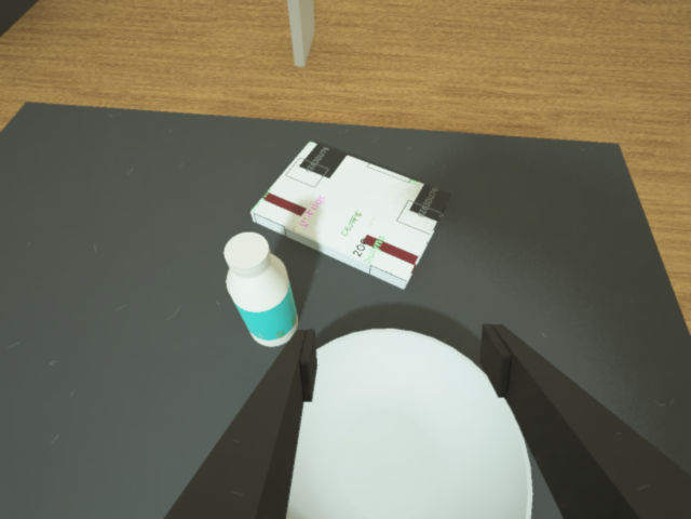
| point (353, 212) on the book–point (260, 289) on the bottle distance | 0.173 meters |
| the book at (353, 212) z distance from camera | 0.429 meters |
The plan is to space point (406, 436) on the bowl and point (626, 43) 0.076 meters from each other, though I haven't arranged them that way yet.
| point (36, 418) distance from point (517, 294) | 0.442 meters |
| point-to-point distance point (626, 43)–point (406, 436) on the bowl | 2.364 meters |
